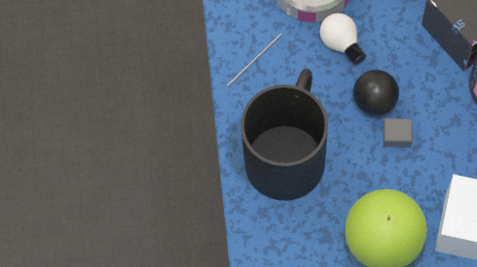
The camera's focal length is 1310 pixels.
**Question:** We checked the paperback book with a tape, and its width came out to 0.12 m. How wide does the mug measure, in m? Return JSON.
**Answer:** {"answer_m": 0.09}

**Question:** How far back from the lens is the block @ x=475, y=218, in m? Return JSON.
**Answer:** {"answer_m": 1.26}

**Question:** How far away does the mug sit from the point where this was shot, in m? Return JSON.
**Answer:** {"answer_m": 1.34}

